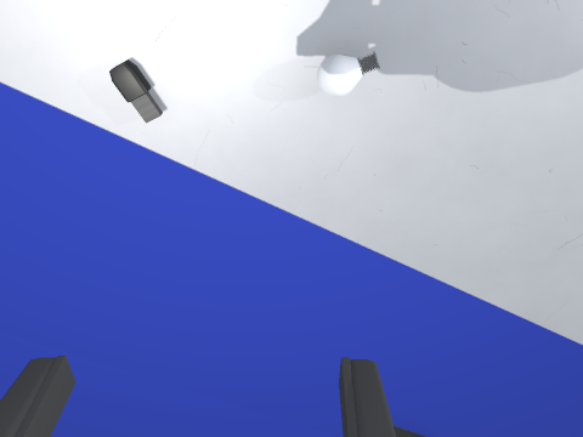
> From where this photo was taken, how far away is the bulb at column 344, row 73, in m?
In camera coordinates, the bulb at column 344, row 73 has a depth of 0.304 meters.
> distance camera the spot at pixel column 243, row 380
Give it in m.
The depth at the spot at pixel column 243, row 380 is 1.823 meters.
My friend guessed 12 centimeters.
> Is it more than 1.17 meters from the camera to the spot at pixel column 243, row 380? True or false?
True.
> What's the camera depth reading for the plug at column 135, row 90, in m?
The z-distance from the camera to the plug at column 135, row 90 is 0.324 meters.
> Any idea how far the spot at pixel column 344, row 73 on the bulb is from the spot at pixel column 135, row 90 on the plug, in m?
Going straight from the spot at pixel column 344, row 73 on the bulb to the spot at pixel column 135, row 90 on the plug covers 0.138 meters.
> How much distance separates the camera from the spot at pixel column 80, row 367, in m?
The camera is separated from the spot at pixel column 80, row 367 by 1.784 meters.
